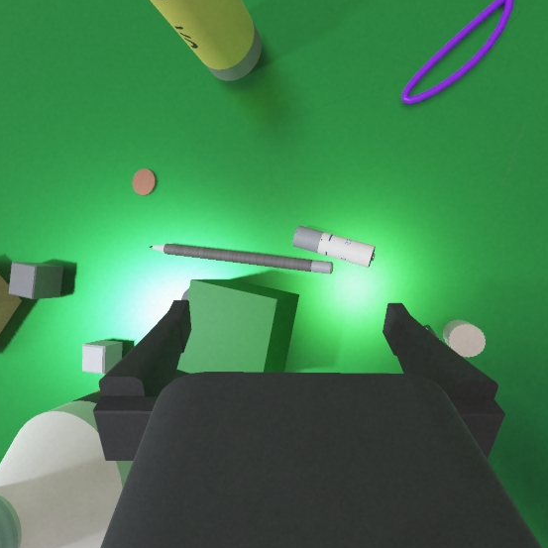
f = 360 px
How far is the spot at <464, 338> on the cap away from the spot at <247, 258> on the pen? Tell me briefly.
Just about 13.8 centimetres.
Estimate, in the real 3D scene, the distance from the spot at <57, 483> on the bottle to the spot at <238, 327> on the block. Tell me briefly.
Roughly 10.3 centimetres.
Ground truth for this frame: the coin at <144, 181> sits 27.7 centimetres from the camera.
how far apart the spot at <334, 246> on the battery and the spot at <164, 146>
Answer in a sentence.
It comes to 15.4 centimetres.
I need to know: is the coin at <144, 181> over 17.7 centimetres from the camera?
yes
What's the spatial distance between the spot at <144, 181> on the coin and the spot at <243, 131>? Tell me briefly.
Straight line: 8.6 centimetres.
